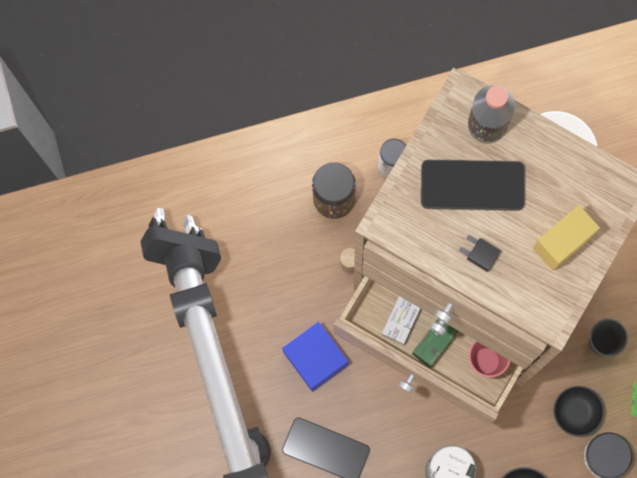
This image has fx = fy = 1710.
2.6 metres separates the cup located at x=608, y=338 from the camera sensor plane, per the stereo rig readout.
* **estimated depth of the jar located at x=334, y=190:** 2.5 metres
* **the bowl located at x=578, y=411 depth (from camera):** 2.6 metres
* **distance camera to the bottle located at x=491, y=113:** 2 metres
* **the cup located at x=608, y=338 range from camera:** 2.6 metres
